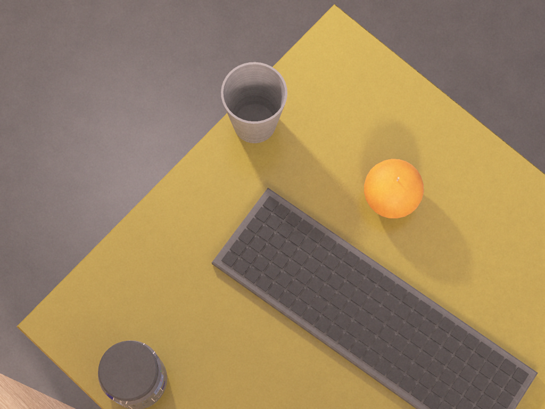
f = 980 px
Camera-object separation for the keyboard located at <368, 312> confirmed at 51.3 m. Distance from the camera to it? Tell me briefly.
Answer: About 51.3 in, going by the photo. Is 51.3 m a typo?
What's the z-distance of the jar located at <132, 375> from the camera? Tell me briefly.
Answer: About 46.8 in from the camera.
